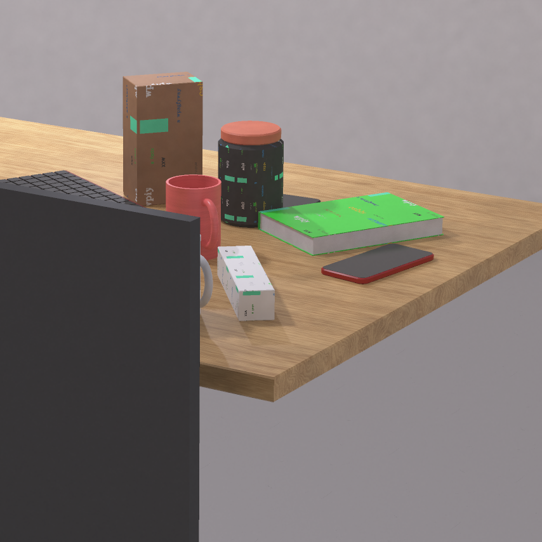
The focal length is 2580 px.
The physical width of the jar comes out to 0.09 m.
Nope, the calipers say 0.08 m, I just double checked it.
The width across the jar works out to 0.08 m.
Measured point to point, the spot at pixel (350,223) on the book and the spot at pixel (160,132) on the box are 0.29 m apart.
